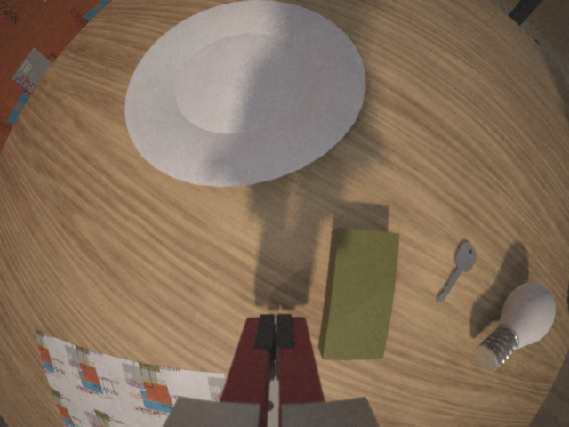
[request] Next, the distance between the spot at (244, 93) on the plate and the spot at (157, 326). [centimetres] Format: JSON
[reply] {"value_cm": 17.1}
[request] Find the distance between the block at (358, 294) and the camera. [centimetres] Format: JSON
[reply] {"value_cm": 12.2}
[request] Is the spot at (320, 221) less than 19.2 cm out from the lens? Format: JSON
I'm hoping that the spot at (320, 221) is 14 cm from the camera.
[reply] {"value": true}
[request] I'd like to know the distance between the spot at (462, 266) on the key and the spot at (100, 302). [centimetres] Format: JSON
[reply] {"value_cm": 26.7}
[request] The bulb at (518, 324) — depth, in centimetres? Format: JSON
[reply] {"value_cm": 10.1}
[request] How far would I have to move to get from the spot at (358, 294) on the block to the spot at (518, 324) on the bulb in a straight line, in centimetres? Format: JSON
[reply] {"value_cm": 13.1}
